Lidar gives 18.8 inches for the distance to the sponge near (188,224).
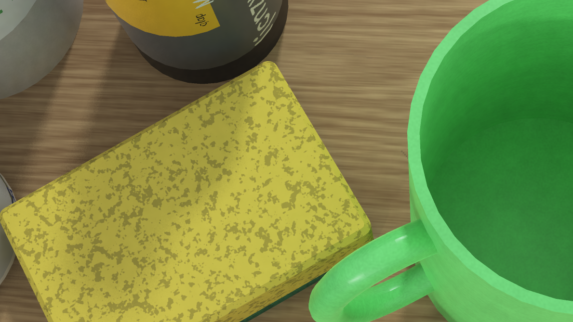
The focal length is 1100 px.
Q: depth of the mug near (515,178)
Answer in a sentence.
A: Along the camera's viewing axis, the mug near (515,178) is 19.8 inches out.
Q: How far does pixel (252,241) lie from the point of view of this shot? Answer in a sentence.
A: Seen from the camera, pixel (252,241) lies at a depth of 18.6 inches.
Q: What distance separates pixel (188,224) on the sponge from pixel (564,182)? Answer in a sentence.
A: Going straight from pixel (188,224) on the sponge to pixel (564,182) covers 6.8 inches.
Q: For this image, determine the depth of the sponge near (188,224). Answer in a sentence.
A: The distance from the camera to the sponge near (188,224) is 18.8 inches.
